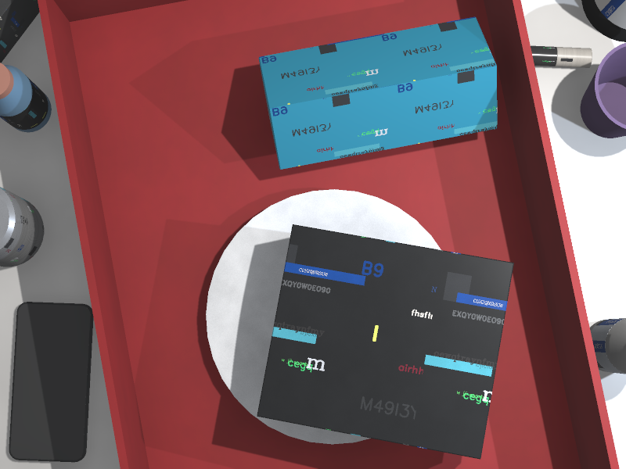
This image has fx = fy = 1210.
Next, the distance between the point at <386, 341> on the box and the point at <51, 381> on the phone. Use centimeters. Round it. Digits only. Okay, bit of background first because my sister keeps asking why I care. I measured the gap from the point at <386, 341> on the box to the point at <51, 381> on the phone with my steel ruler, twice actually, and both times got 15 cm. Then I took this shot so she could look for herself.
15
